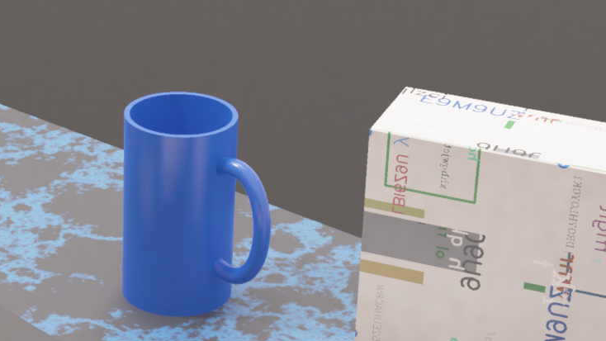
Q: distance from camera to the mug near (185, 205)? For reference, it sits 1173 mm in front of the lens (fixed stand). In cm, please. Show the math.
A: Distance from the camera = 117.3 cm (as stated)
So the depth is 117.3 cm.
